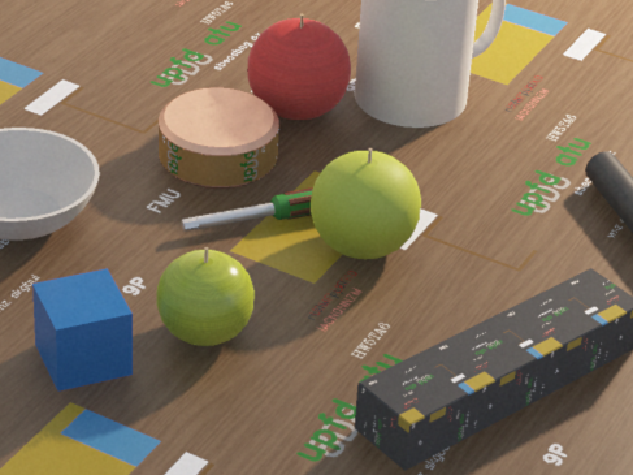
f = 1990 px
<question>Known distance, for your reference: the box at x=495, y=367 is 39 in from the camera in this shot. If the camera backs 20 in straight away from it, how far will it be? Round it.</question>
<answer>59 in</answer>
